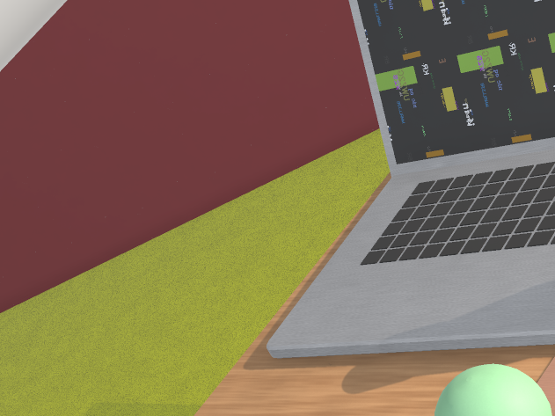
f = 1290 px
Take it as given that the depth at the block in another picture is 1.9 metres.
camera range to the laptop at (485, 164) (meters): 1.059
